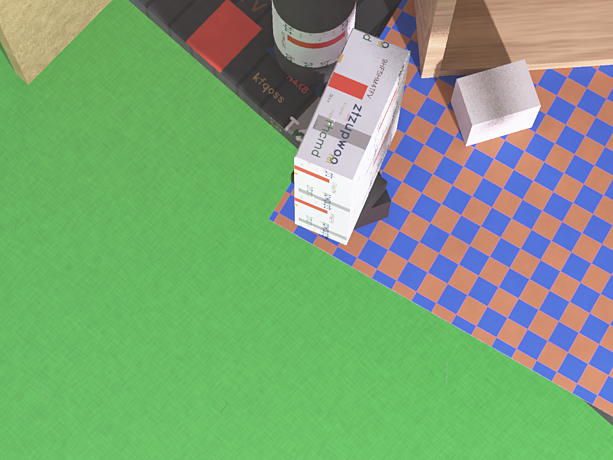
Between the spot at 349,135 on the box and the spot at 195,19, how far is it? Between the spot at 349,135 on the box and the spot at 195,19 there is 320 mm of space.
320 mm.
